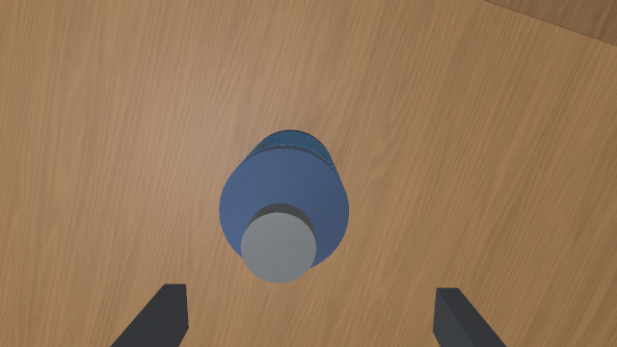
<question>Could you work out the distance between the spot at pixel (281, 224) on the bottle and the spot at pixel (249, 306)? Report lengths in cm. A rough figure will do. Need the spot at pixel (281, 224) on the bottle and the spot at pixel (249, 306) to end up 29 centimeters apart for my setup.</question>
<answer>20</answer>
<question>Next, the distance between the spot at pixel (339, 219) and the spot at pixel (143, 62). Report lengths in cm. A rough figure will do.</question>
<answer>20</answer>
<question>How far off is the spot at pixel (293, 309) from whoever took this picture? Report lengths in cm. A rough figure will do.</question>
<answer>32</answer>
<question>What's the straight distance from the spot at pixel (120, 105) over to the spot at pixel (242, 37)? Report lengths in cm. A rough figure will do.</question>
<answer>11</answer>
